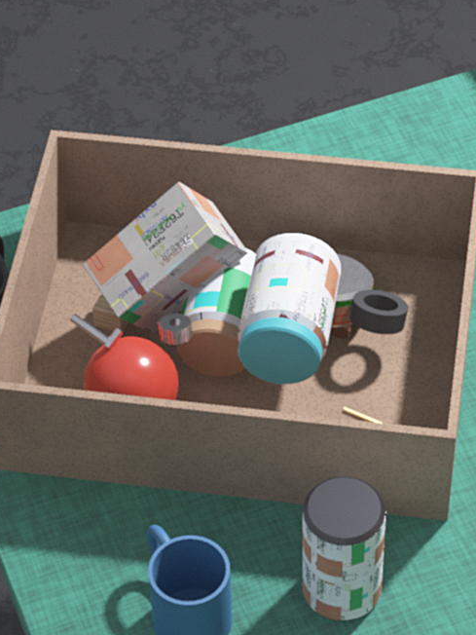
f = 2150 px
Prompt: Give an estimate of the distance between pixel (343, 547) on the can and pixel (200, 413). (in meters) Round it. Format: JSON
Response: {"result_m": 0.2}

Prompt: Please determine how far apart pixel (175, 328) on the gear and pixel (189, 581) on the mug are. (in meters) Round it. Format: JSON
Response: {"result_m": 0.2}

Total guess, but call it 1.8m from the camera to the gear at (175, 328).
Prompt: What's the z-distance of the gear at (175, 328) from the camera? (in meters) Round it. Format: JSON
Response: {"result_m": 1.9}

